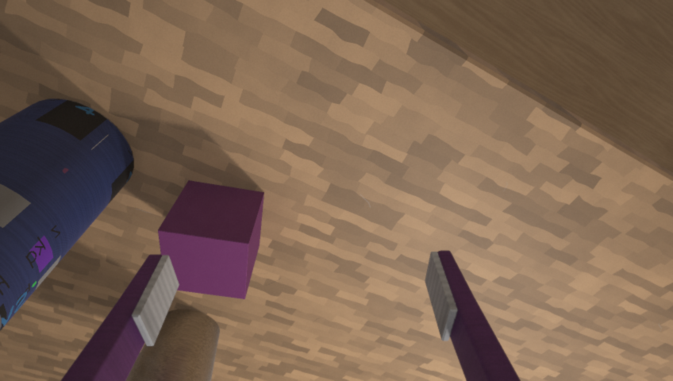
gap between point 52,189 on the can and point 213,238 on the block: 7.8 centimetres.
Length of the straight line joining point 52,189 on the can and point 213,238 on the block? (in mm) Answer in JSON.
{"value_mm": 78}
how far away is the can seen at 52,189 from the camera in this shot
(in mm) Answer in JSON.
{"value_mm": 172}
